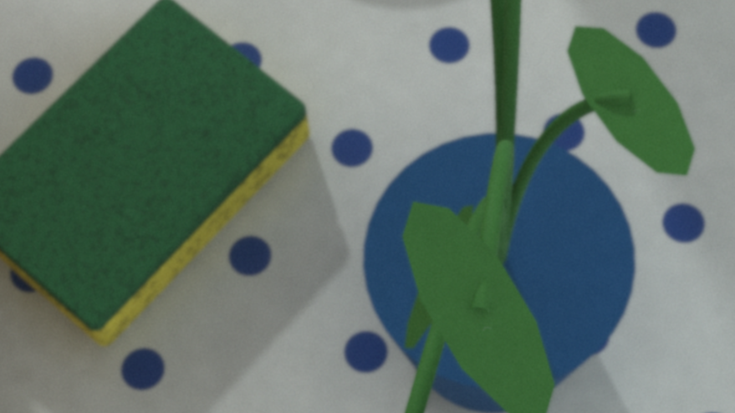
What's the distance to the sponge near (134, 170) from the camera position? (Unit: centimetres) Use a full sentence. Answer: The distance from the camera to the sponge near (134, 170) is 61.5 centimeters.
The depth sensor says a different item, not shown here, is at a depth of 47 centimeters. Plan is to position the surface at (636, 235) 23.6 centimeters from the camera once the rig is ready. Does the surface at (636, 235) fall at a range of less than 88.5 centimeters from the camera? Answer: Yes.
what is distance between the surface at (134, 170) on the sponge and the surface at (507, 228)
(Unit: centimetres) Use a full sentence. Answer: The distance from the surface at (134, 170) on the sponge to the surface at (507, 228) is 16.2 centimeters.
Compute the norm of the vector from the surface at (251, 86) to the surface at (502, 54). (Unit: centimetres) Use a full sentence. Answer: Between the surface at (251, 86) and the surface at (502, 54), the distance is 21.5 centimeters.
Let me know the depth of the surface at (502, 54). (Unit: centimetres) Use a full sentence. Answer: Seen from the camera, the surface at (502, 54) lies at a depth of 42.3 centimeters.
